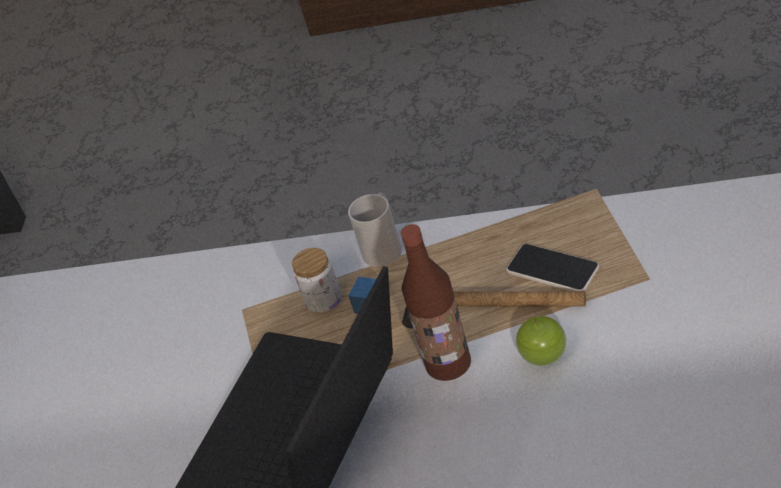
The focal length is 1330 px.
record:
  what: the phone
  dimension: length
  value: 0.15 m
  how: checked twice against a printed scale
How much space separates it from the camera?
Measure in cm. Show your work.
Physical size = 15.0 cm (as stated)
Opposite edges: (513, 257), (592, 278)
Apparent size = √((592 - 513)² + (278 - 257)²) = 82 px
Depth = focal length × physical size / apparent size = 1330 × 15.0 / 82 = 243.3 cm
